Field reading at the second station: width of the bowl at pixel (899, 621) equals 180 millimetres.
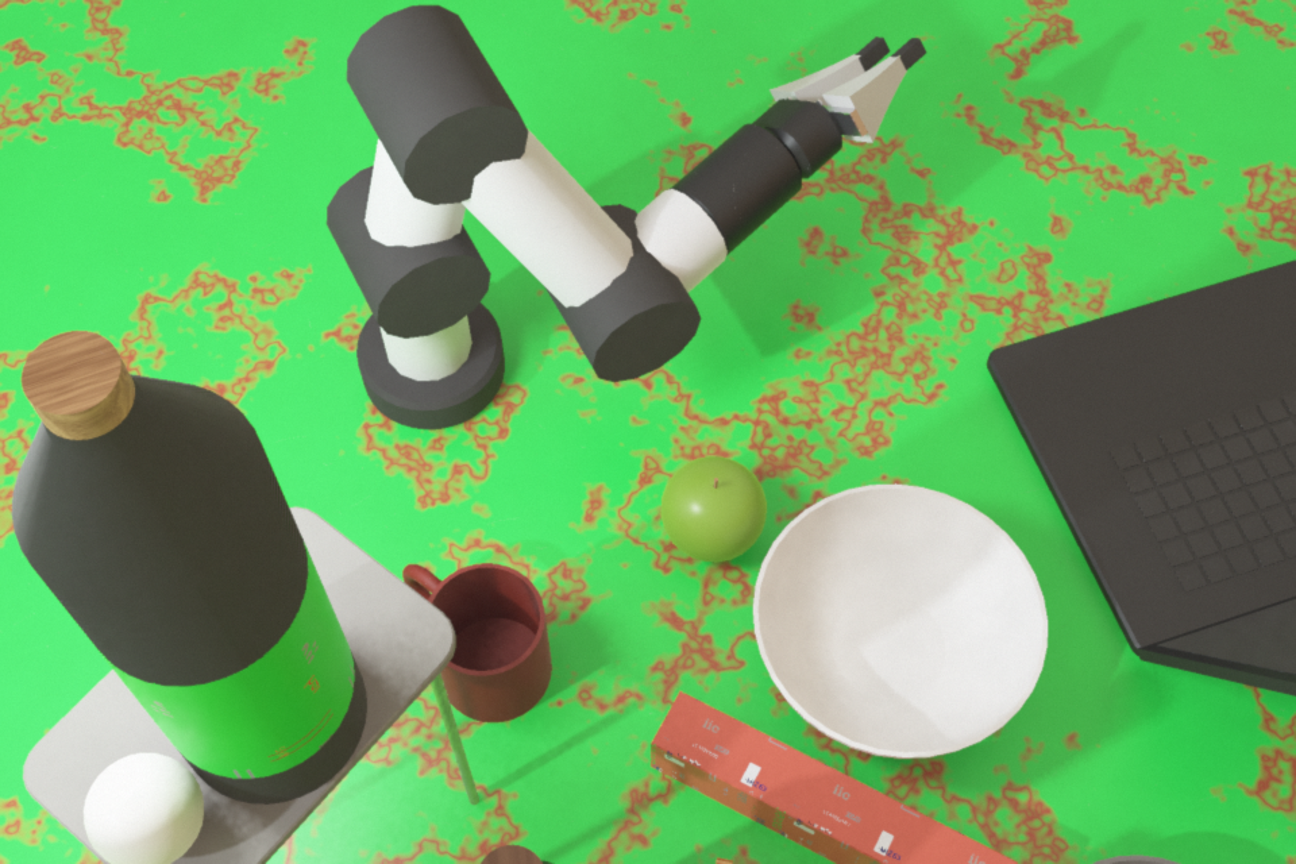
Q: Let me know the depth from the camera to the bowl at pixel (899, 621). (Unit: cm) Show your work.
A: Real size = 18.0 cm (from the question)
Opposite edges: (755, 621), (1046, 621)
Apparent size = 1046 − 755 = 291 px
Focal length ≈ 1630 px
Distance = focal length × real size / apparent size = 1630 × 18.0 / 291 = 100.8 cm
